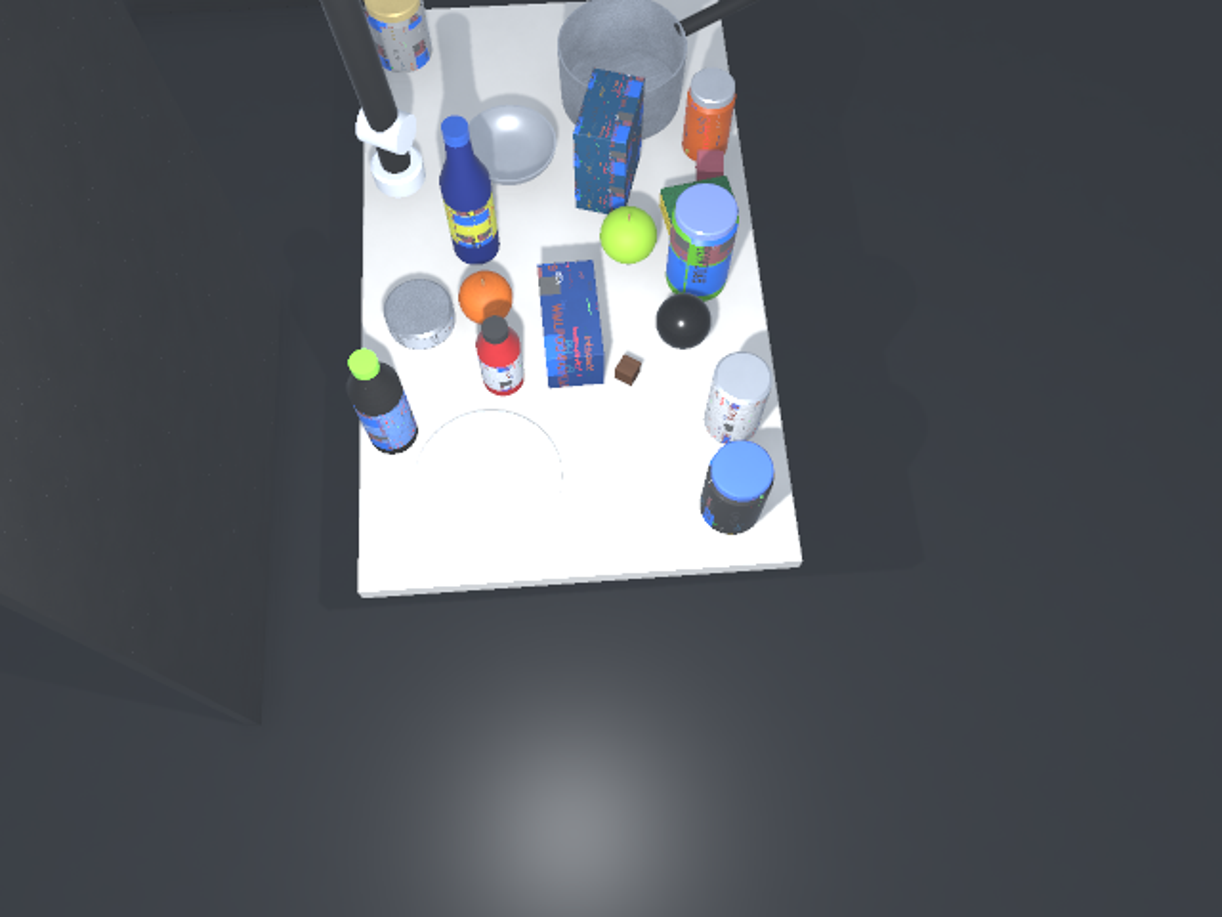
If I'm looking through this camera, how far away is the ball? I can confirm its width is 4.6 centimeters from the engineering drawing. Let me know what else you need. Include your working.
Real size = 4.6 cm (given)
Edges: (663, 341), (701, 303)
Size in the image = √((701 - 663)² + (341 - 303)²) = 54 px
Focal length ≈ 1070 px
Depth = focal length × real size / size in the image = 1070 × 4.6 / 54 = 91.1 cm
